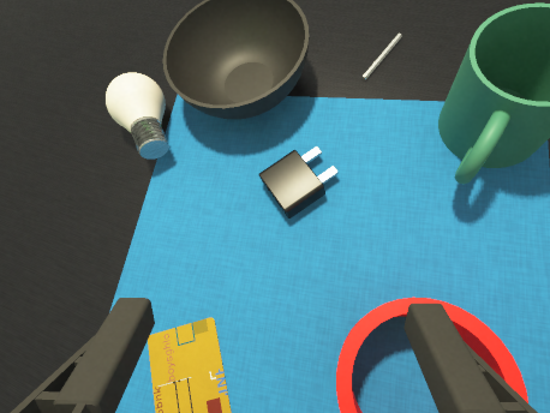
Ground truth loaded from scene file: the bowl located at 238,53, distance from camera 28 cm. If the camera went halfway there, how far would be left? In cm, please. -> 14
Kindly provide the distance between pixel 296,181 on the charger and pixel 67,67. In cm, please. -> 25.5
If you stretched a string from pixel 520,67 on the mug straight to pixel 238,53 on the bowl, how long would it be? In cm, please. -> 19.5
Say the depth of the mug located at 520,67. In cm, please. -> 21.1
